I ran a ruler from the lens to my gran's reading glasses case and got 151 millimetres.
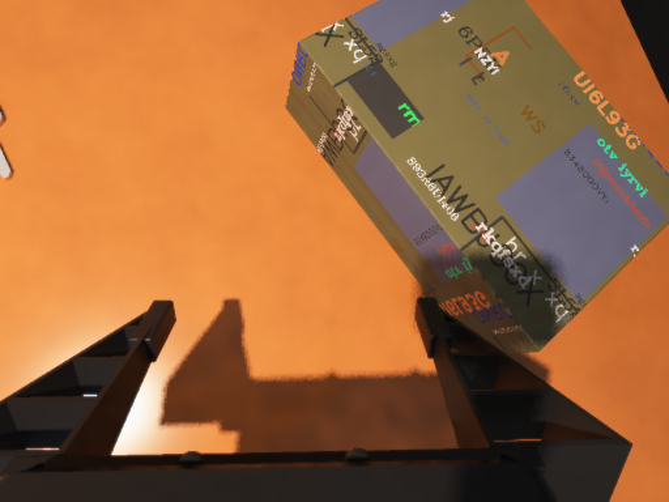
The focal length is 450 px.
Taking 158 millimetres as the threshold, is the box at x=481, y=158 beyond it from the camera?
Yes.
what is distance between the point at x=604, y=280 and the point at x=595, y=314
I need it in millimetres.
77 millimetres.
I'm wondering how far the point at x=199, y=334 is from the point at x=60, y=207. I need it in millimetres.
98 millimetres.
